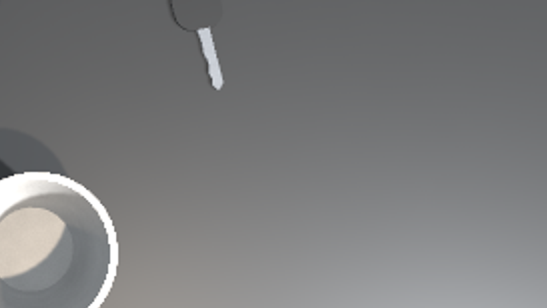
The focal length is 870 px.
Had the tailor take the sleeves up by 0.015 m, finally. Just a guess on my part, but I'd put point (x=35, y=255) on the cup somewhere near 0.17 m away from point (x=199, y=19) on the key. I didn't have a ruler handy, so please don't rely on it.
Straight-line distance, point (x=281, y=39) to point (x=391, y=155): 0.088 m.
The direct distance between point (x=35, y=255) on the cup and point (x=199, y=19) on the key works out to 0.152 m.
